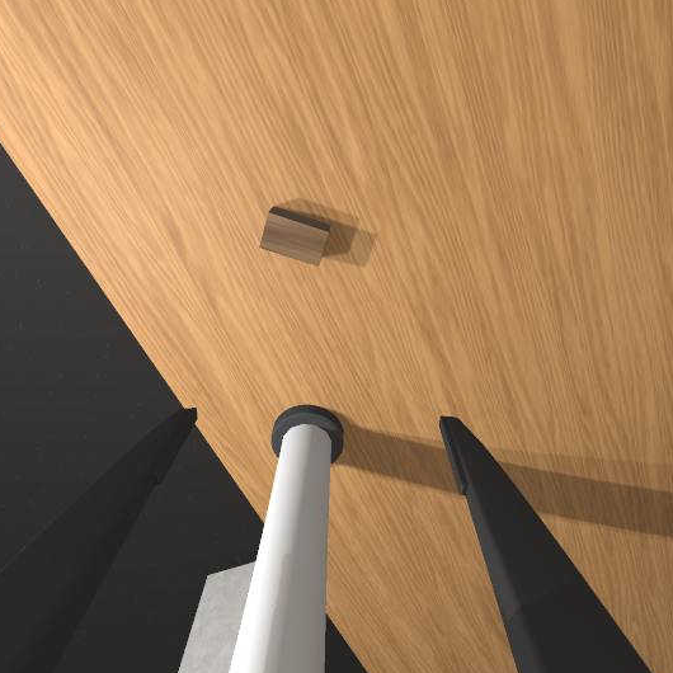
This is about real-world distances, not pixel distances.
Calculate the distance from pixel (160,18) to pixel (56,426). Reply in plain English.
About 1557 mm apart.
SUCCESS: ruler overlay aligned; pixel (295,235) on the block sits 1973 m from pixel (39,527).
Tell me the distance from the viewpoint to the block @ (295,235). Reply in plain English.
419 mm or so.
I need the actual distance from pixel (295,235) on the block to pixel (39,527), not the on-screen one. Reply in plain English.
1973 m can't be right. It looks like about 1973 mm.
